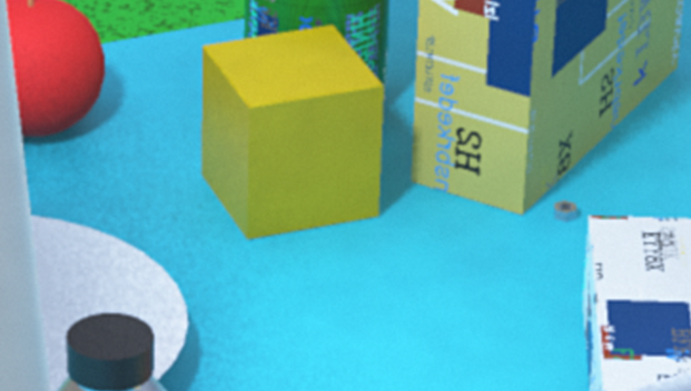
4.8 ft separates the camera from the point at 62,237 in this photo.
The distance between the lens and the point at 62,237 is 4.8 ft.
